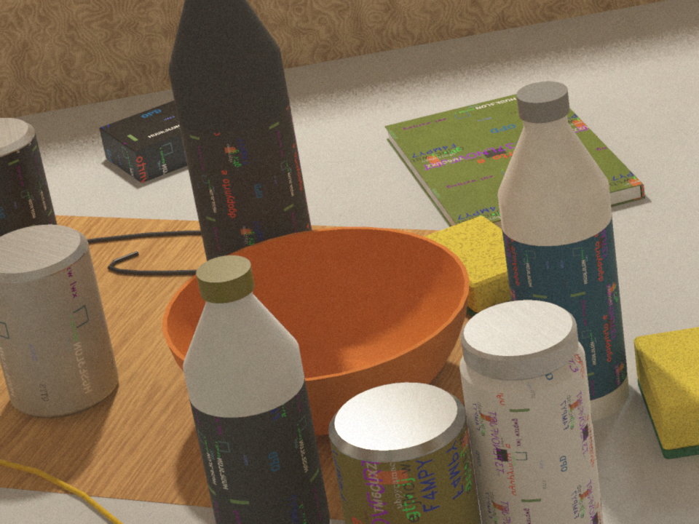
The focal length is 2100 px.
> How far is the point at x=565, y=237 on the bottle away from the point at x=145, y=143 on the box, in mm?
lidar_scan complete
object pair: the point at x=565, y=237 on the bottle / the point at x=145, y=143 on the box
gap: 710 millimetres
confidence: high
It comes to 710 millimetres.
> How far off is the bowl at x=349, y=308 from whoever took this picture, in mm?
The depth is 1815 millimetres.
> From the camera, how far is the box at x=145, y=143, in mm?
The depth is 2178 millimetres.
